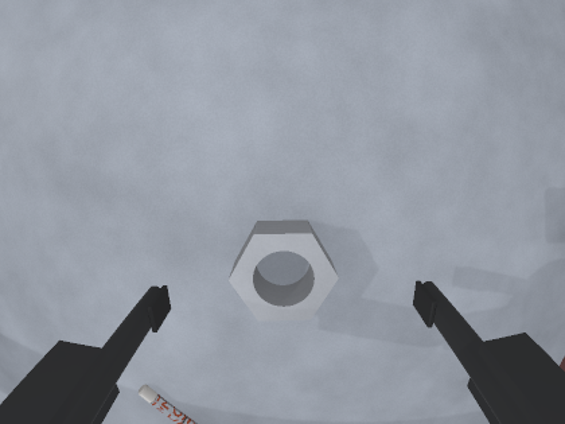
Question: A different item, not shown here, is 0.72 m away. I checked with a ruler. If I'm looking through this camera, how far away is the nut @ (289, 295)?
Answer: 0.142 m

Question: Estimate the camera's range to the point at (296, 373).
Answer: 0.166 m

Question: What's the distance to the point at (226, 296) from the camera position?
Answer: 0.154 m

